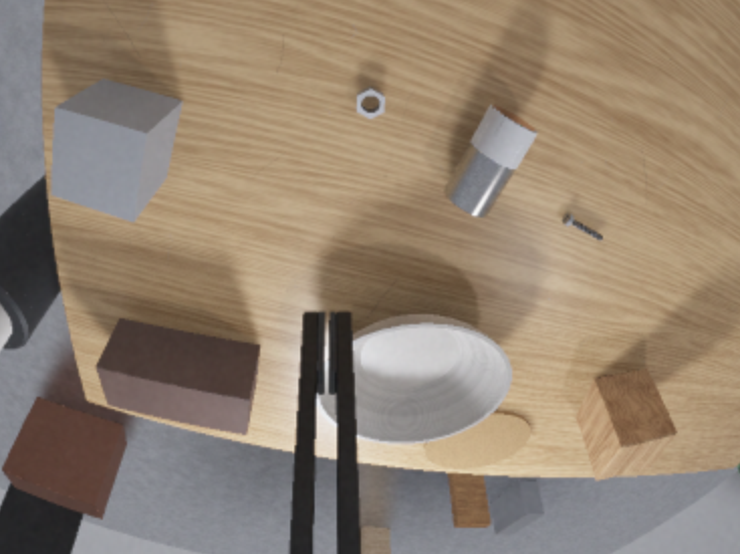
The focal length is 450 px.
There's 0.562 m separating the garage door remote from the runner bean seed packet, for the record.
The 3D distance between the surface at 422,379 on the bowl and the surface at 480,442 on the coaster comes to 0.119 m.
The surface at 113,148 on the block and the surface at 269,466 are 2.387 m apart.
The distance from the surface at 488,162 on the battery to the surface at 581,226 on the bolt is 0.087 m.
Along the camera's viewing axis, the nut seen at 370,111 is 0.2 m out.
